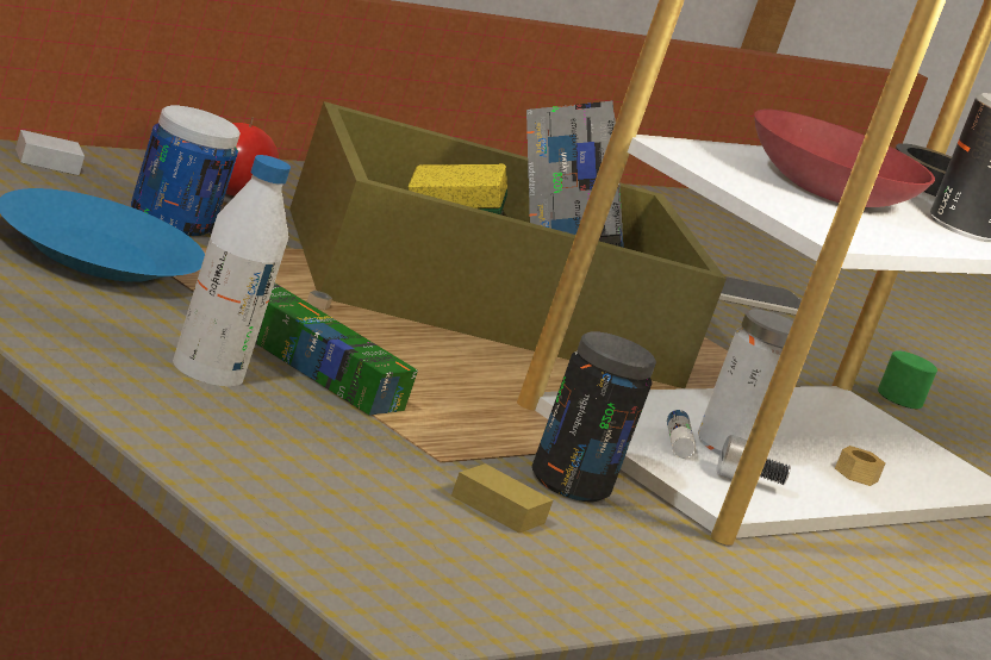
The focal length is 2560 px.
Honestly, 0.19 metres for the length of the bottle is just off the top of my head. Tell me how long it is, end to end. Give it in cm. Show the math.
Distance ≈ 209.5 cm
Edge pixels: (204, 382), (274, 158)
Size in pixels = √((274 − 204)² + (382 − 158)²) = 235 px
Actual size = distance × size in pixels ÷ focal length = 209.5 × 235 ÷ 2560 = 19.2 cm
